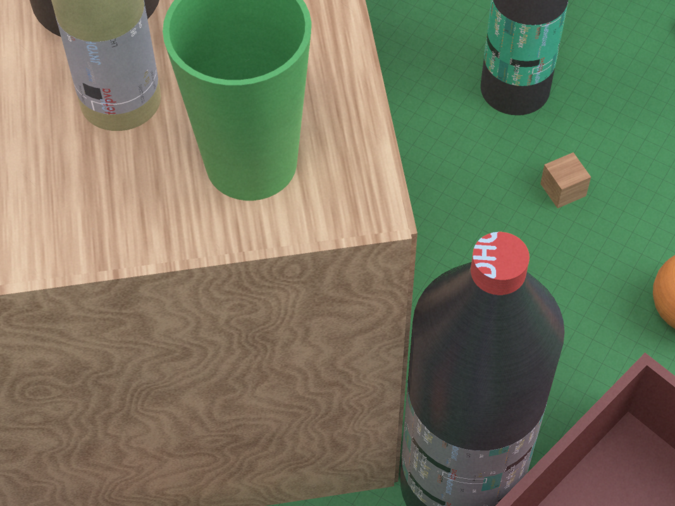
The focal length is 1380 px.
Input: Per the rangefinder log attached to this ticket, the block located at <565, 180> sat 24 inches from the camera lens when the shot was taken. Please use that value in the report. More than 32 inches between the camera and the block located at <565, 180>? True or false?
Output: false
